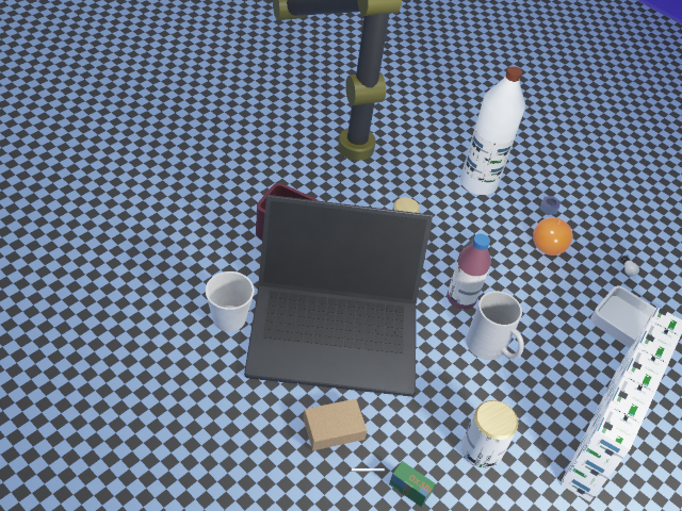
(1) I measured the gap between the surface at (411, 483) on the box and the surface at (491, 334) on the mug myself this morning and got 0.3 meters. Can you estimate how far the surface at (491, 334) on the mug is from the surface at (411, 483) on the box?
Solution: 0.3 meters.
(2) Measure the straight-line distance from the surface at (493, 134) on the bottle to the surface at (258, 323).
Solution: 0.6 meters.
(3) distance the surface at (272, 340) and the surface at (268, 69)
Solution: 0.8 meters.
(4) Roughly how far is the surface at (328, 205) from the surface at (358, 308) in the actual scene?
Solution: 0.2 meters.
